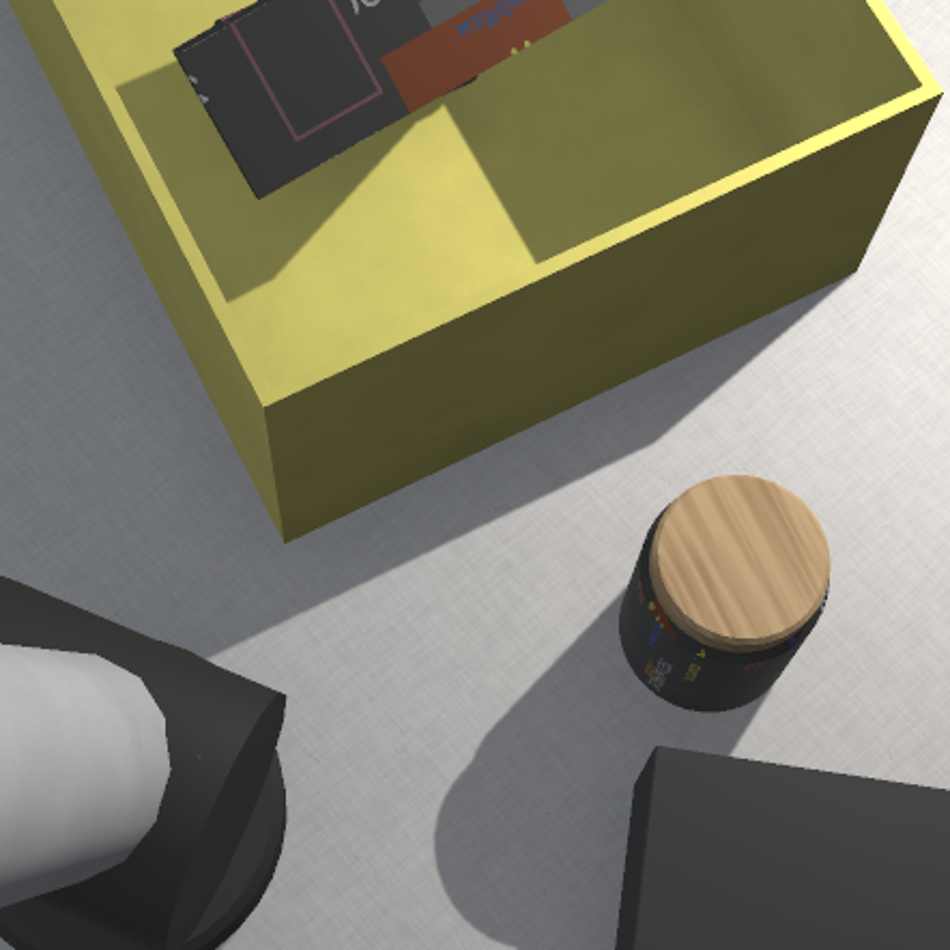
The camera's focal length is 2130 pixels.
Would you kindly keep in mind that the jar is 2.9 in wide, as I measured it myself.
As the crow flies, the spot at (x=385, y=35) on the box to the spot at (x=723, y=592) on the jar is 10.3 in.
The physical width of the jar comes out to 2.9 in.
